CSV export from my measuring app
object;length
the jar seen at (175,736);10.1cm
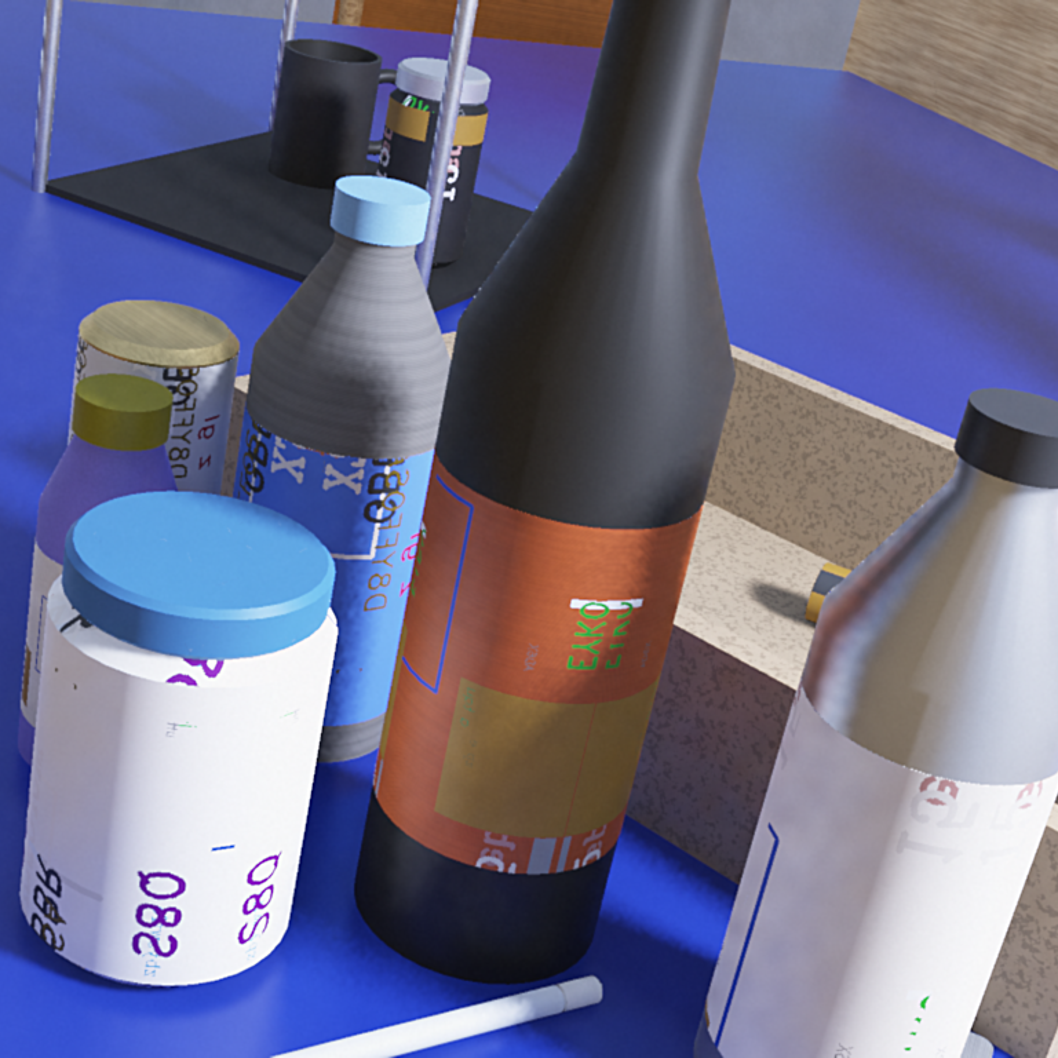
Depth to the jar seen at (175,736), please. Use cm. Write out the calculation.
Physical span = 10.1 cm (your figure)
Opposite edges: (130, 984), (212, 495)
Apparent span = √((212 - 130)² + (984 - 495)²) = 496 px
Focal length ≈ 1900 px
Depth = focal length · physical span / apparent span = 1900 · 10.1 / 496 = 38.7 cm
